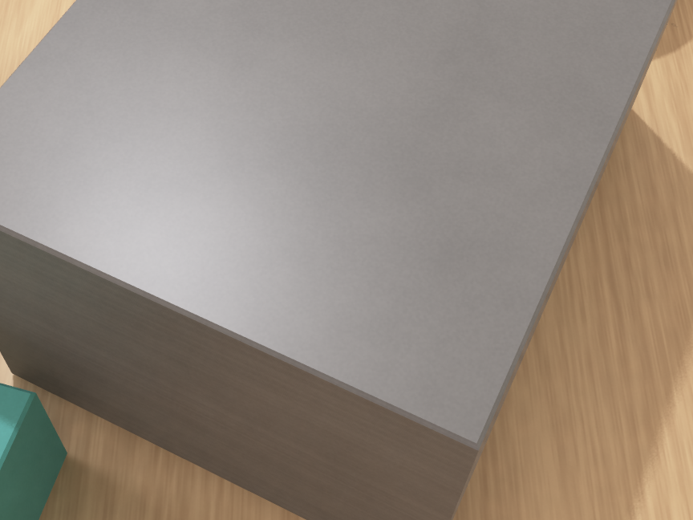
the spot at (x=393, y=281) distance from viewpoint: 0.199 meters
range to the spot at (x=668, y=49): 0.354 meters
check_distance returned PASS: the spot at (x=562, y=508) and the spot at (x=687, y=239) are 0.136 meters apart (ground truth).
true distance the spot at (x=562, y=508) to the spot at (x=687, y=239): 0.136 meters
